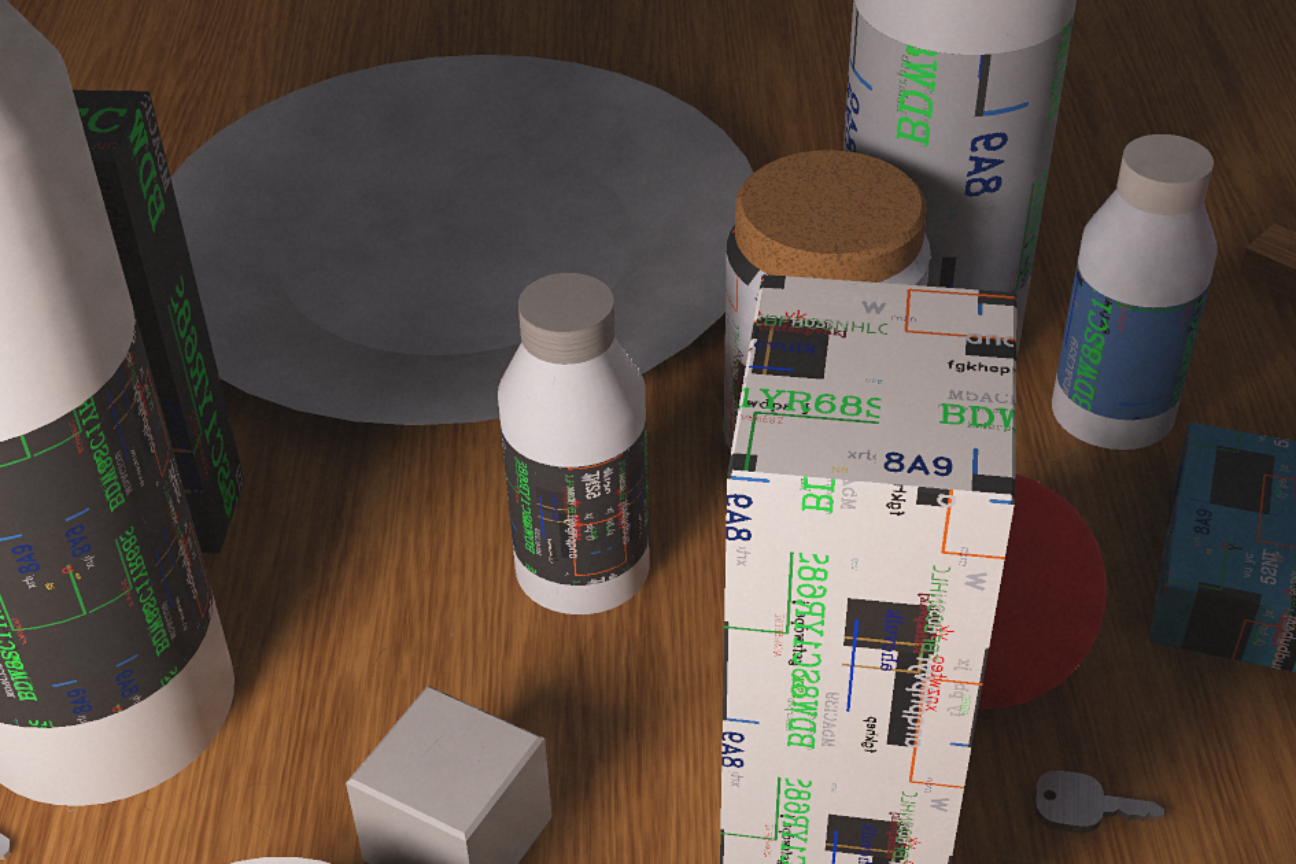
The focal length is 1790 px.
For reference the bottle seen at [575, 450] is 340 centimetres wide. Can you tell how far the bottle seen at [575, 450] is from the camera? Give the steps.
340 centimetres can't be right, so I'll go by the picture.
True size ≈ 4.7 cm
Endpoints: (502, 445), (646, 441)
Size in the image = √((646 − 502)² + (445 − 441)²) = 144 px
Distance from the camera = focal length × true size ÷ size in the image = 1790 × 4.7 ÷ 144 = 58.4 cm
